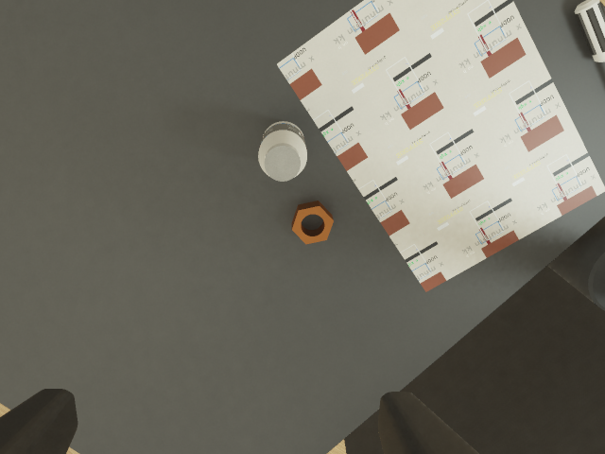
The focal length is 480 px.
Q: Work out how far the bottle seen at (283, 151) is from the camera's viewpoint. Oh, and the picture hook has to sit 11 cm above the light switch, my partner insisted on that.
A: 40 cm
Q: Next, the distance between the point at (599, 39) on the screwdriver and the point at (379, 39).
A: 19 cm
